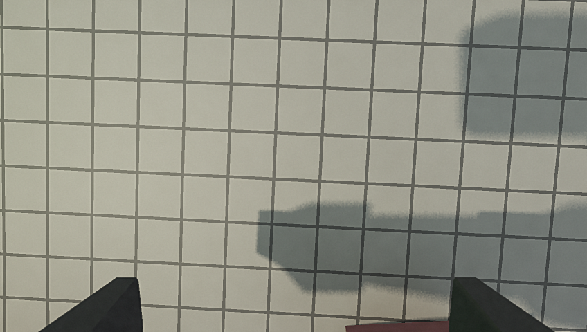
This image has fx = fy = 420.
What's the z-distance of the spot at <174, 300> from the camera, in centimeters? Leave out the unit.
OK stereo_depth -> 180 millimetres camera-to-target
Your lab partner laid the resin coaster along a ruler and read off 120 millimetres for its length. 18
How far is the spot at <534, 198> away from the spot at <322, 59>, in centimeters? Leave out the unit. 10.4
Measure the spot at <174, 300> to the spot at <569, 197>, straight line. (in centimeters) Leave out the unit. 17.2
